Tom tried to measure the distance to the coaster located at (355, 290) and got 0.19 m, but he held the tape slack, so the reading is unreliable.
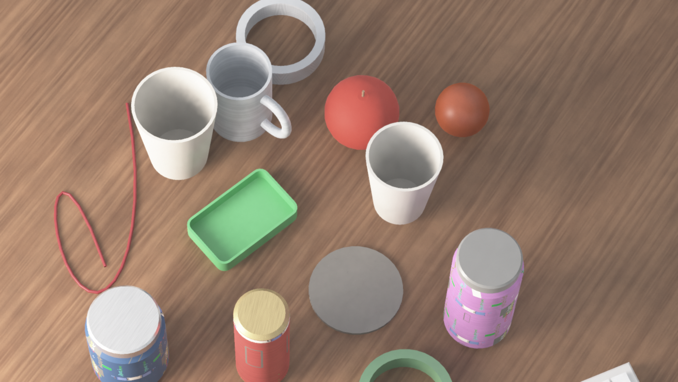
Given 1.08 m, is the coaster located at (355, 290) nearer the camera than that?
no

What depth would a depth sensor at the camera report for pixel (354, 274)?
around 2.2 m

